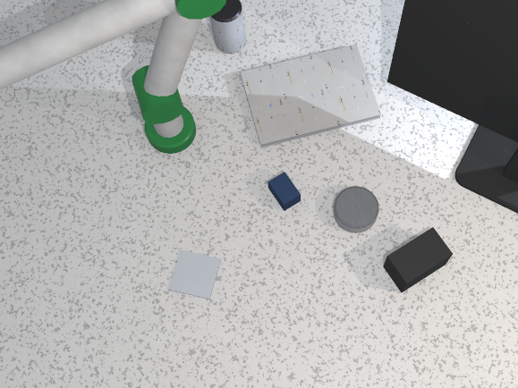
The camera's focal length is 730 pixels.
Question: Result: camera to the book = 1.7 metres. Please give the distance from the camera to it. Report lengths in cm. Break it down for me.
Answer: Distance ≈ 170.0 cm (your figure)
There's nothing to calculate: the depth is 170.0 cm.
